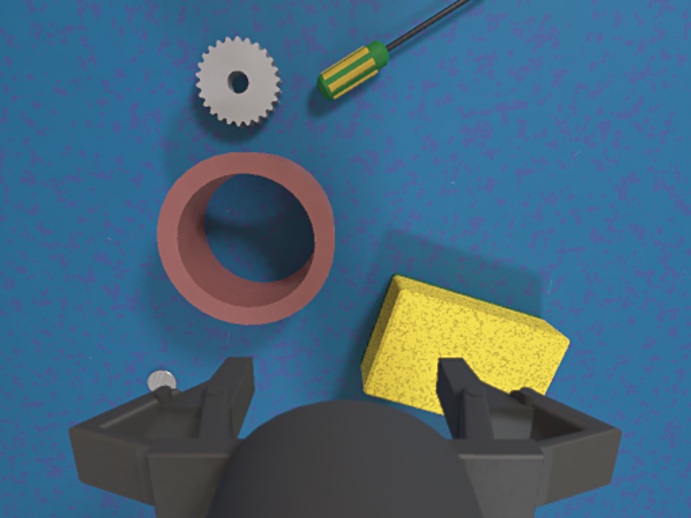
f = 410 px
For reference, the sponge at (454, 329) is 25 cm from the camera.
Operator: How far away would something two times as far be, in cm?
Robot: That would be 50 cm.
